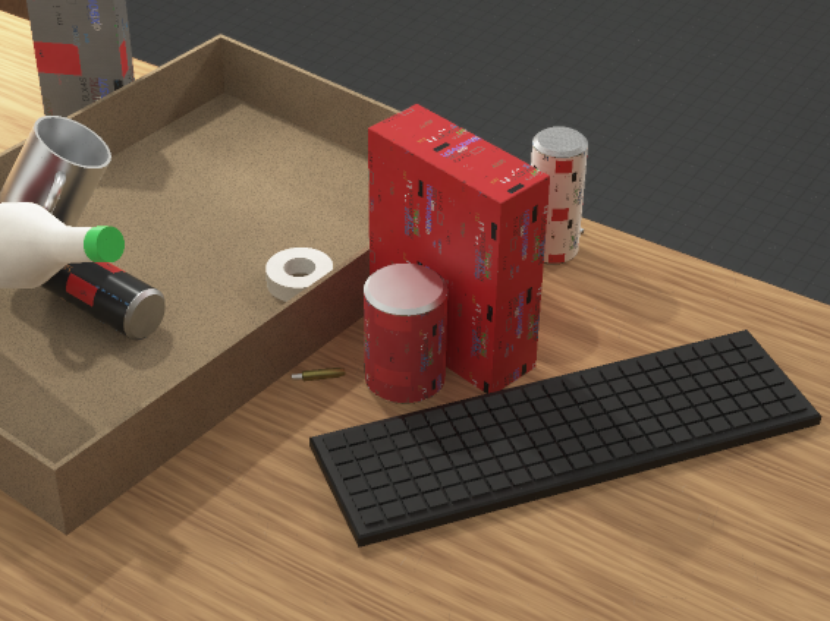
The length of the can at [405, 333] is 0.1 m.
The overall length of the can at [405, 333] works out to 0.1 m.
